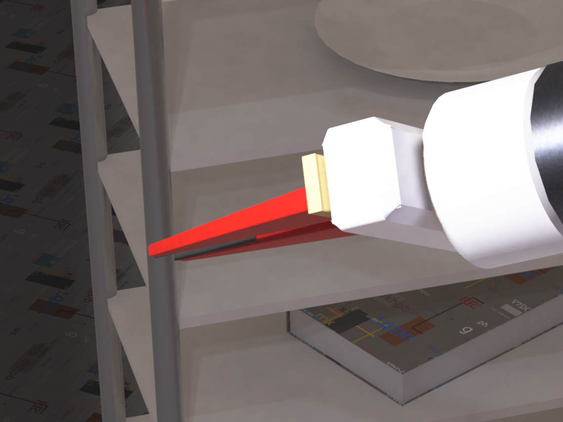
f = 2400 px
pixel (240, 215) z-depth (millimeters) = 814
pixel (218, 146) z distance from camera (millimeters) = 1727
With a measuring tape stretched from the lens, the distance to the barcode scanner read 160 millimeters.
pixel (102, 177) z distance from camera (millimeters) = 1972
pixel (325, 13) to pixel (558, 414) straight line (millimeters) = 466
